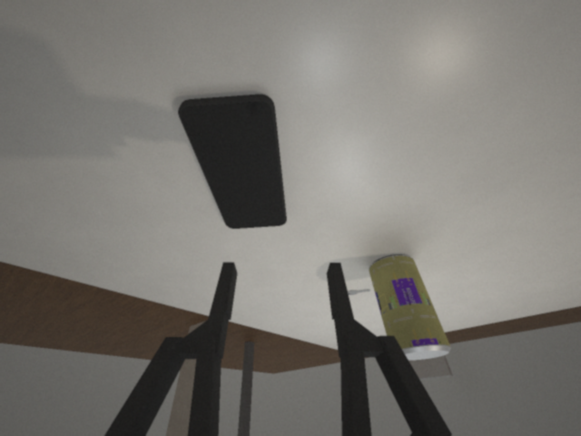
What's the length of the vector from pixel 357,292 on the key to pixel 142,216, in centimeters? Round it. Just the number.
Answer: 36
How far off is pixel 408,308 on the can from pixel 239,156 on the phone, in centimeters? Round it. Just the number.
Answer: 26
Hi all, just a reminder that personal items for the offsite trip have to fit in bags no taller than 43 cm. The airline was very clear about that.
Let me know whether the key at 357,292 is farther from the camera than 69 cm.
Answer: no
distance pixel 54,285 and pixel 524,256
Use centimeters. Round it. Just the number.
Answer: 251
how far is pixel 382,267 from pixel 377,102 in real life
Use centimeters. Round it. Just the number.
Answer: 23
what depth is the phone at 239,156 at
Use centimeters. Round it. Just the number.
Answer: 19
